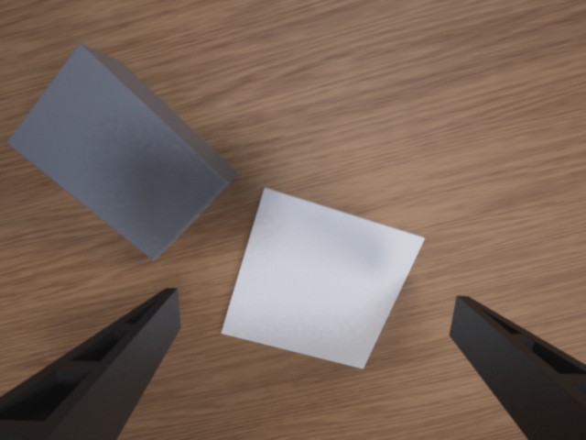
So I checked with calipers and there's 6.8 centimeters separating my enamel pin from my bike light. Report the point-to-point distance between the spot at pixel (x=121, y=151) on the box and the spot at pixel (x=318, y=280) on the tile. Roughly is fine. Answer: about 10 centimeters
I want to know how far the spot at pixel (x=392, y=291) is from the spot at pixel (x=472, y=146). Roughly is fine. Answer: about 7 centimeters
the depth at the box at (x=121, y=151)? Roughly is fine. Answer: about 10 centimeters
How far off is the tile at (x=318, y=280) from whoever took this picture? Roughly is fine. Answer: about 14 centimeters
